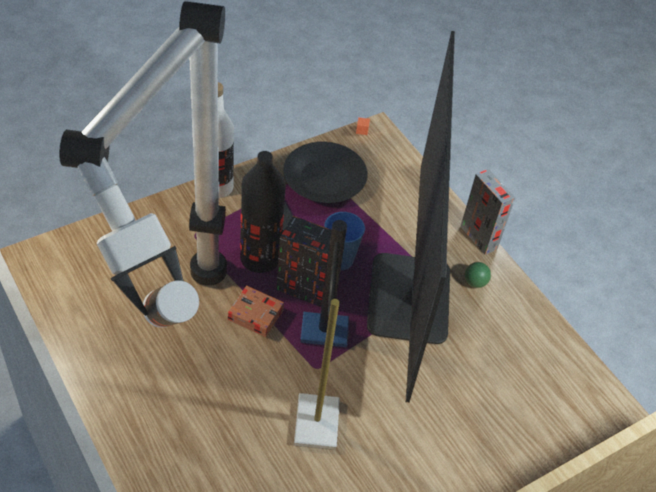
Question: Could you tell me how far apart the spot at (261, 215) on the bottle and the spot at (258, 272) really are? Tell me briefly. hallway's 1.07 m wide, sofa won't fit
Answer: Estimated: 0.19 m.

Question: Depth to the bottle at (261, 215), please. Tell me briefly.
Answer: It's about 1.92 m away.

